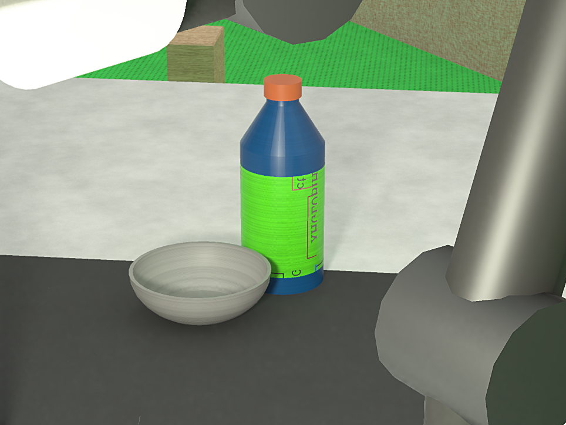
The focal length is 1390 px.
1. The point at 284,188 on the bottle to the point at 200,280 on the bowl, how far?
10.7 cm
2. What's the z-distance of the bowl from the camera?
113 cm
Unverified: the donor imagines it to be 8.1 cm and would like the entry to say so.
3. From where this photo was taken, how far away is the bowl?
113 cm
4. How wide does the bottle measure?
6.7 cm
